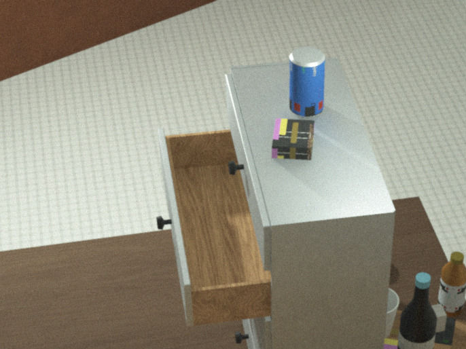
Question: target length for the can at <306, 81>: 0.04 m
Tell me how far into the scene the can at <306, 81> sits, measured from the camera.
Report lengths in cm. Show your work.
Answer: Physical span ≈ 13.2 cm
Opposite edges: (307, 47), (307, 117)
Span in the image = 117 − 47 = 70 px
Focal length ≈ 1180 px
Depth = focal length × physical span / span in the image = 1180 × 13.2 / 70 = 222.5 cm
